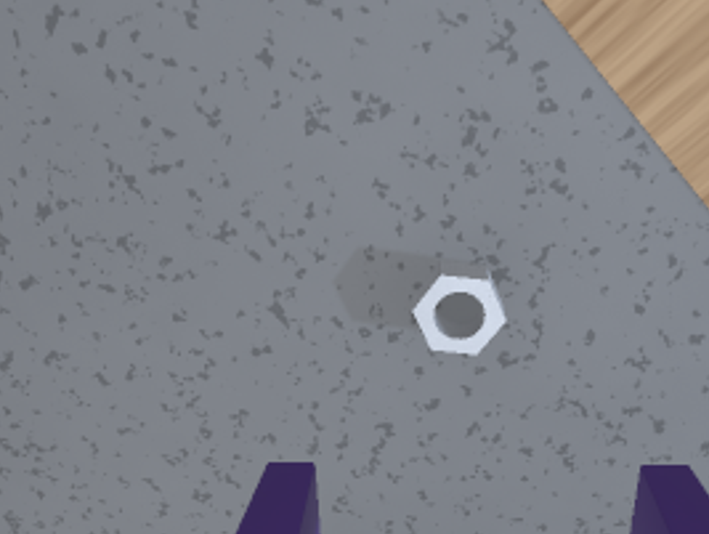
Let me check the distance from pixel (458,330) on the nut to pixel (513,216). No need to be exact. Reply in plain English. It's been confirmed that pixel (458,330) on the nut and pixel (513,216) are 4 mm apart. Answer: 4 mm can't be right. It looks like about 4 centimetres.
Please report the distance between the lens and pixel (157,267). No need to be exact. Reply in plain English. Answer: 25 centimetres.
